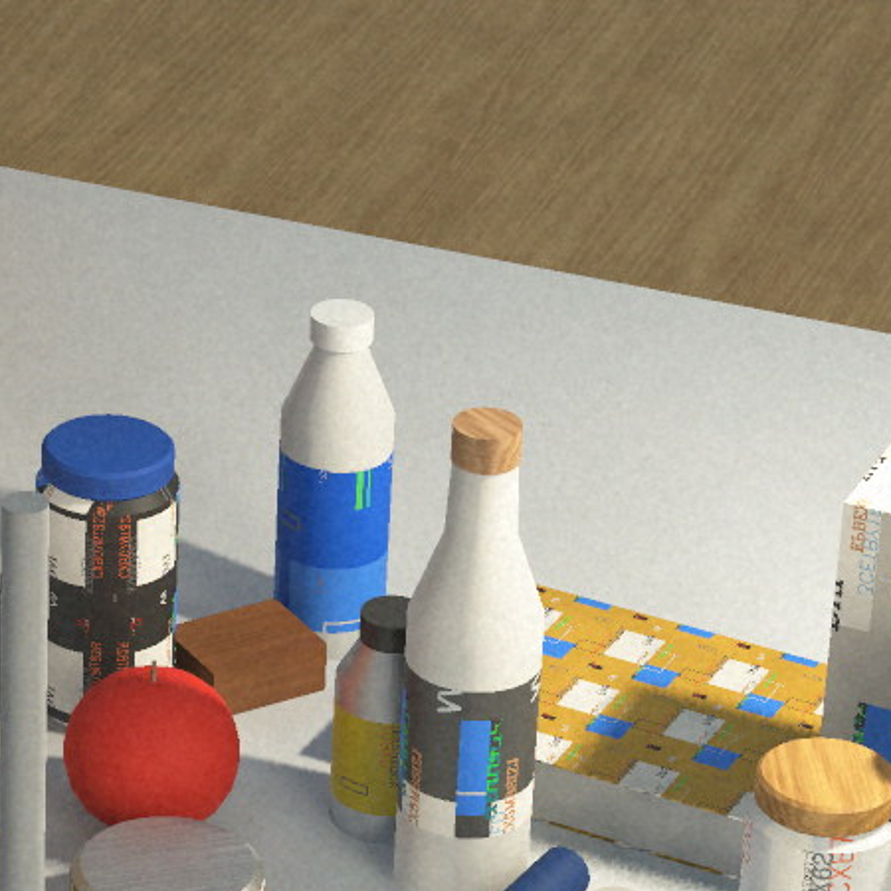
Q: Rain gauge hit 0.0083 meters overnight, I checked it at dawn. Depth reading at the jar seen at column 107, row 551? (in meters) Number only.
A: 2.38
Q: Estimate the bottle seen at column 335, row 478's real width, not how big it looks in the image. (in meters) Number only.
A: 0.05
